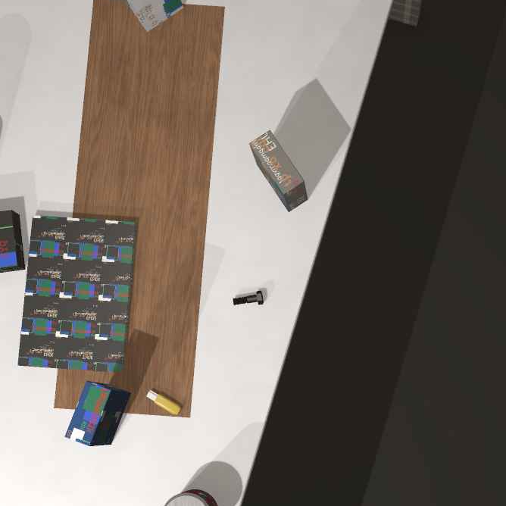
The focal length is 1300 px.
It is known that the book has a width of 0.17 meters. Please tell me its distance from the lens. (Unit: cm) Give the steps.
True size = 17.0 cm, as given
Edge pixels: (25, 289), (130, 298)
Size in the image = √((130 − 25)² + (298 − 289)²) = 105 px
Distance = focal length × true size ÷ size in the image = 1300 × 17.0 ÷ 105 = 210.5 cm
